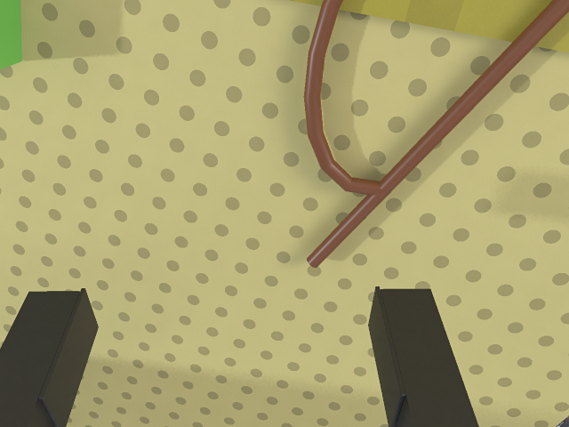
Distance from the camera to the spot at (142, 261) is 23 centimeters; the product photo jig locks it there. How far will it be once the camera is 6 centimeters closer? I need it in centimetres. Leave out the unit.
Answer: 17
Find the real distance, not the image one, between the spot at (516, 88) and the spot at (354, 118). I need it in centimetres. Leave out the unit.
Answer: 5
